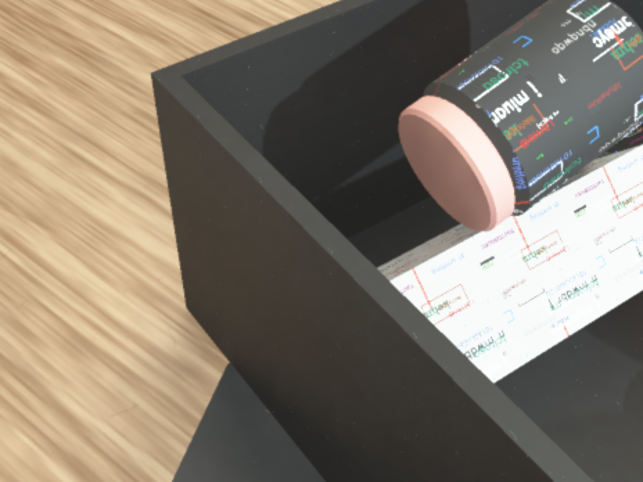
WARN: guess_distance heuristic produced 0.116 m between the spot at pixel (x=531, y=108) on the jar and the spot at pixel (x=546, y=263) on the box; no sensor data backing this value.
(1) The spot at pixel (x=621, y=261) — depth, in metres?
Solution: 0.521 m
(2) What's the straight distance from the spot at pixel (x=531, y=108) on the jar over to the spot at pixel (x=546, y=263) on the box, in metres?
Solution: 0.09 m
